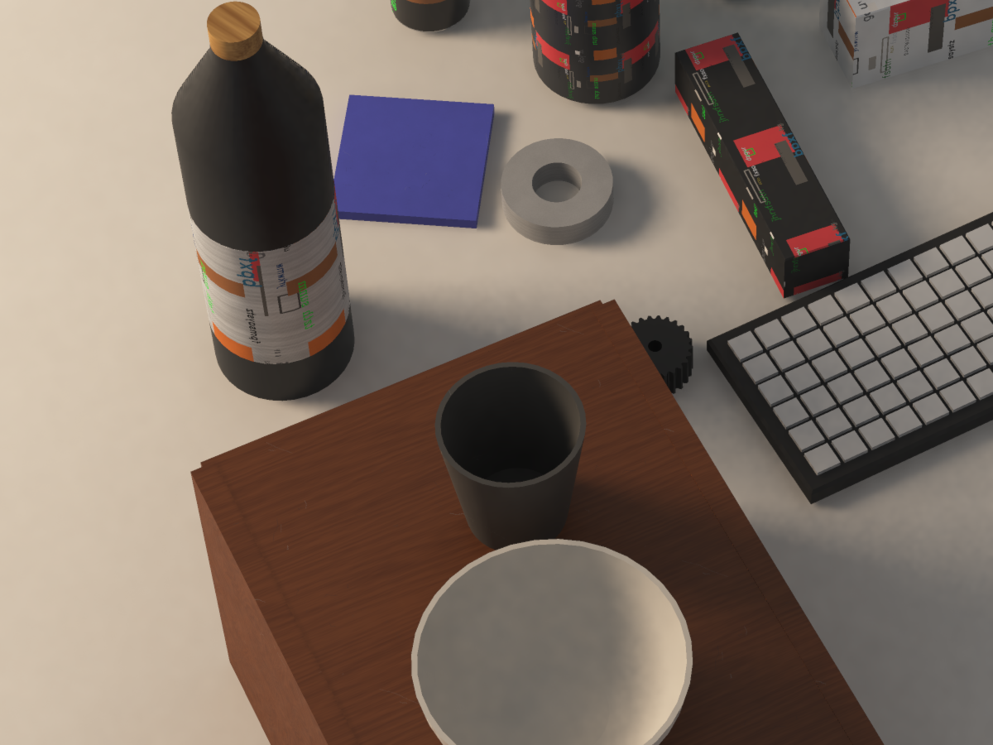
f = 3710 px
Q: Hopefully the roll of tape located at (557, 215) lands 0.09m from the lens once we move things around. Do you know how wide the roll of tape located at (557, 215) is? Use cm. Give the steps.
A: Depth ≈ 236.3 cm
Opposite edges: (501, 191), (612, 191)
Size in pixels = 612 - 501 = 111 px
Real size = depth * size in pixels / focal length = 236.3 * 111 / 3710 = 7.1 cm
